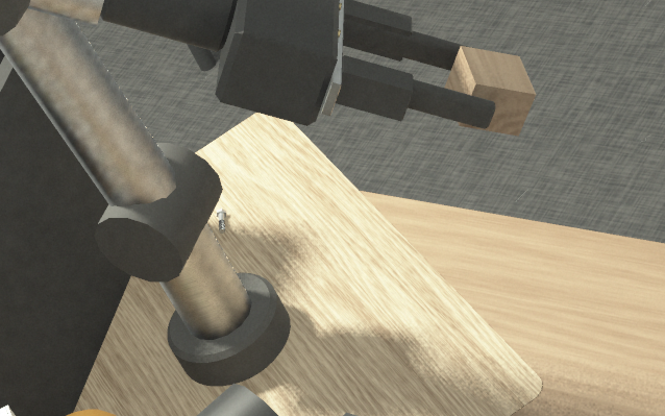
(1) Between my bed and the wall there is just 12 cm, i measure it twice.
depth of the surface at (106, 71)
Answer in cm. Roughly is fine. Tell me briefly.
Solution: Depth: 148 cm.
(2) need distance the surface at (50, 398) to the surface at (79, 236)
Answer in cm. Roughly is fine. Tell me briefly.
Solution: They're about 13 cm apart.
